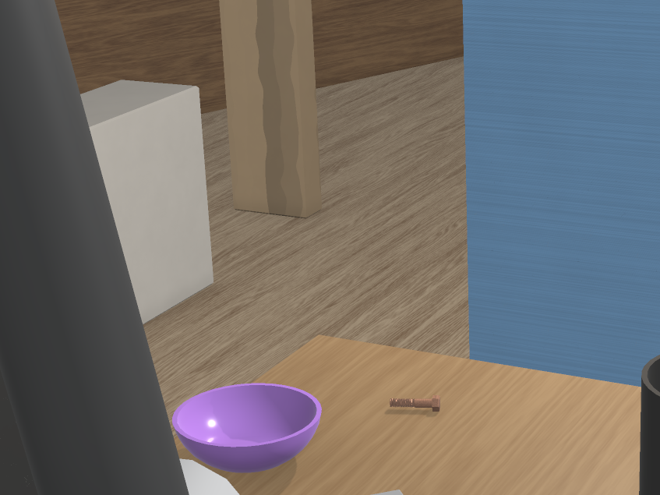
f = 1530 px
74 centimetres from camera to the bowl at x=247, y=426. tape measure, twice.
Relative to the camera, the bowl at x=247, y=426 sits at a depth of 74 centimetres.
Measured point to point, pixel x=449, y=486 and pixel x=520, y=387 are 11 centimetres apart.
